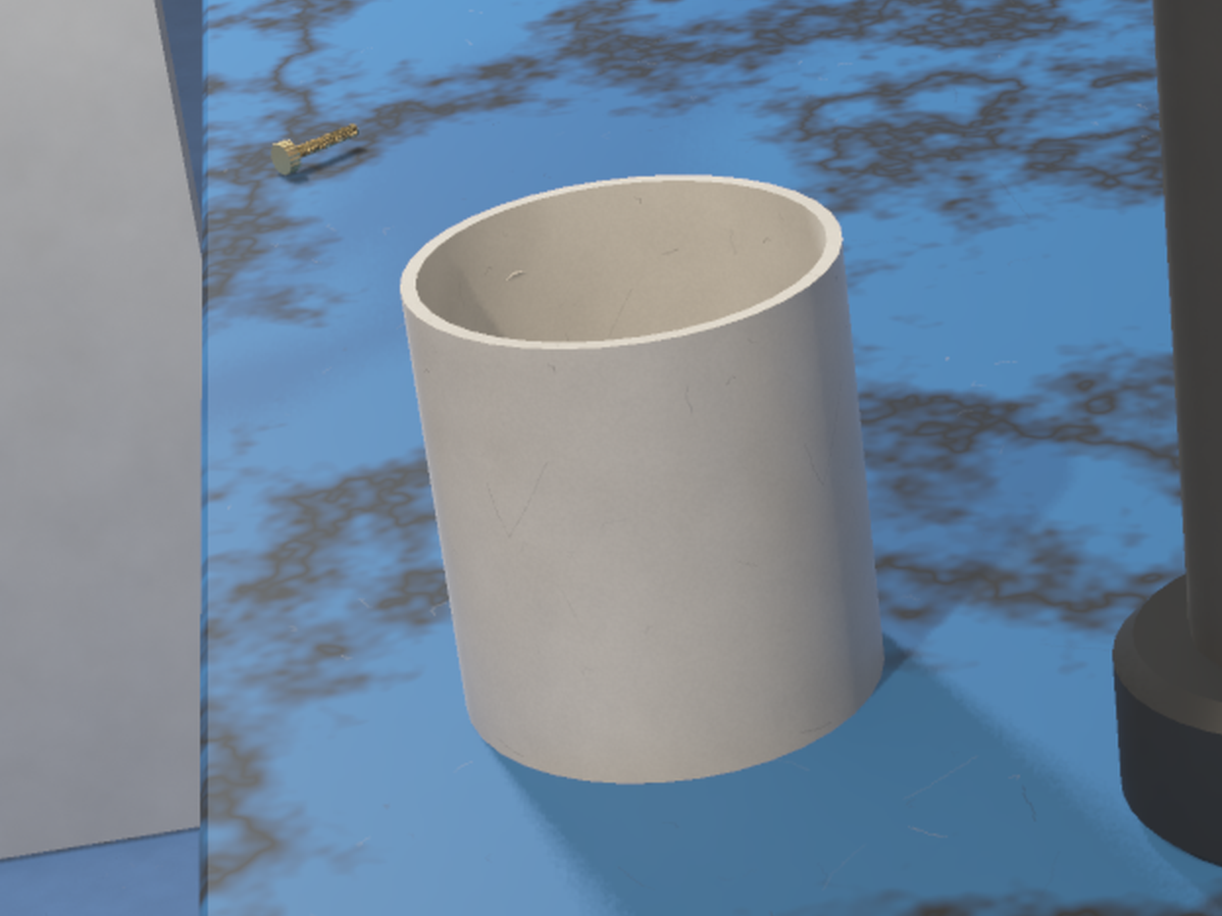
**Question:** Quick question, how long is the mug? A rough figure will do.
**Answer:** around 0.13m

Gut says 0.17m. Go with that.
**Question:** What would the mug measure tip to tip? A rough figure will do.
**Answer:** Around 0.13m long.

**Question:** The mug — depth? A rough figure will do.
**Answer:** 0.65m.

